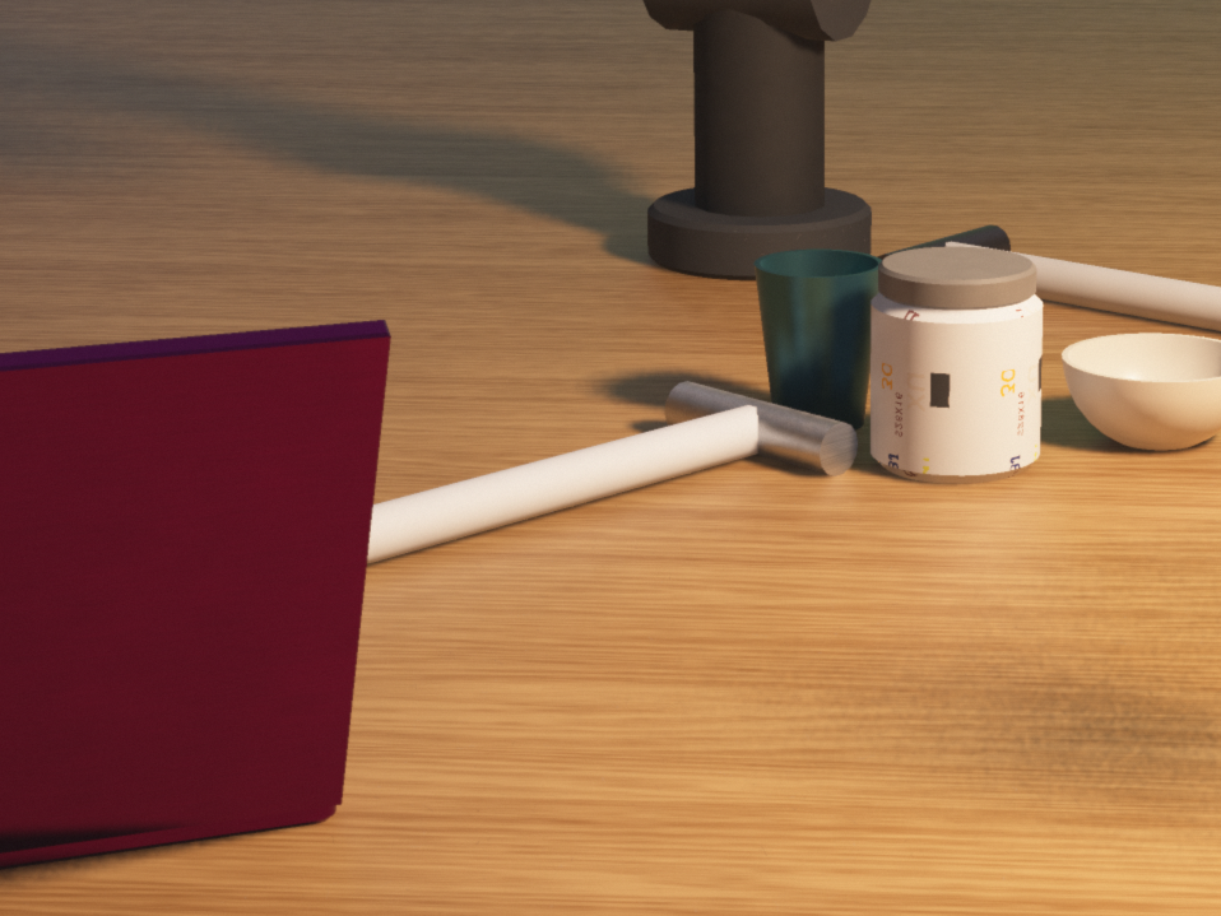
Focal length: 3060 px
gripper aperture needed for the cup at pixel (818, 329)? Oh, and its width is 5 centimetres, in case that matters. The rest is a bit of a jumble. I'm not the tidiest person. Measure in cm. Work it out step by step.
Actual size ~ 5.0 cm (given)
No estimate is needed, so the answer is 5.0 cm.
